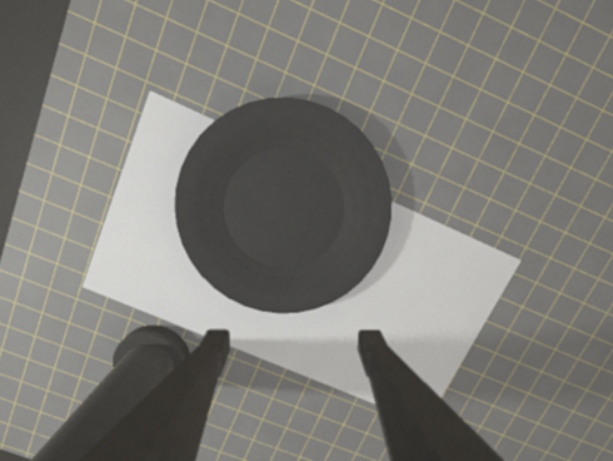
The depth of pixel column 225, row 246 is 41 centimeters.
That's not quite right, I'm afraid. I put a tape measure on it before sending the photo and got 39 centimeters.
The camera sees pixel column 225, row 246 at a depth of 39 centimeters.
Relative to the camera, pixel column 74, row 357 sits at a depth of 42 centimeters.
